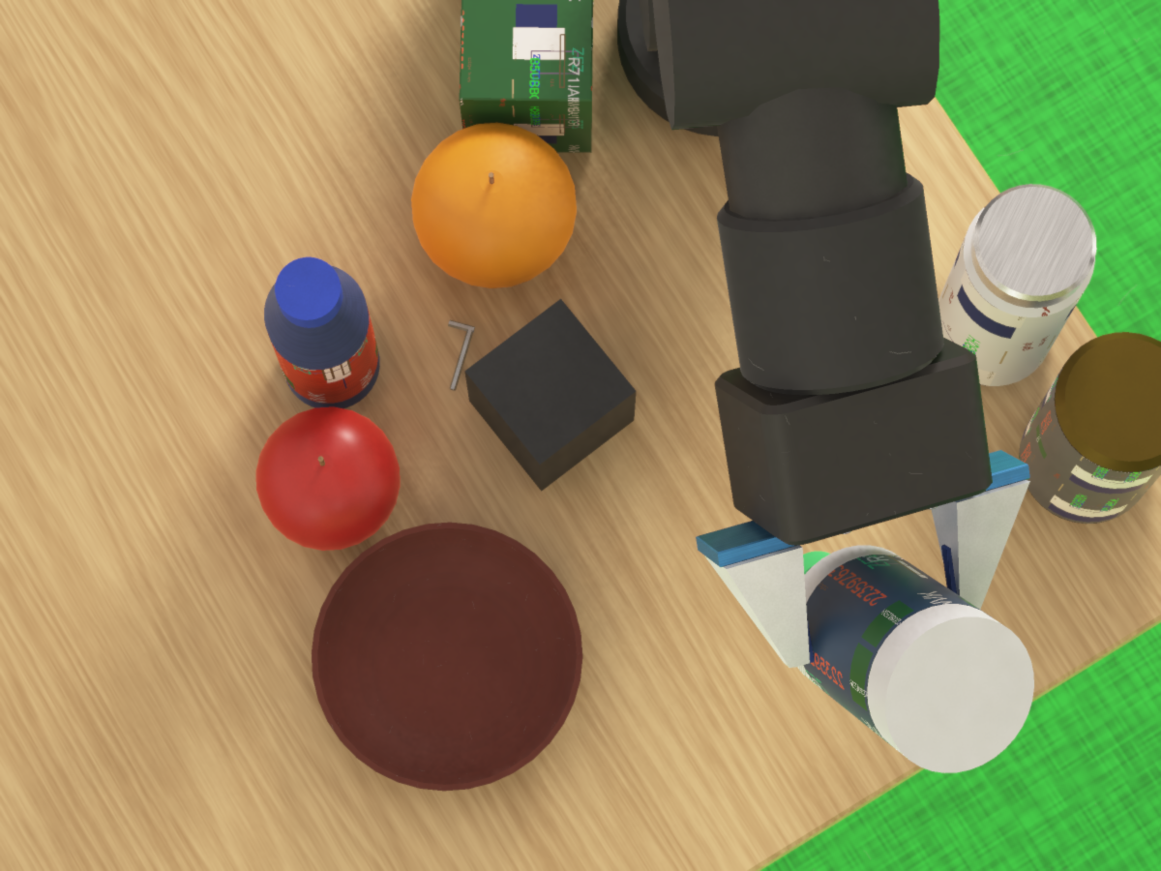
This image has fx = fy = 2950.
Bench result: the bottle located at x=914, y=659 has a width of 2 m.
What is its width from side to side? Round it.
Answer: Roughly 2 inches. The 2 m figure must have the wrong number or unit.
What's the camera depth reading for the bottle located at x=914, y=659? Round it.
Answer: It's about 40 inches away.
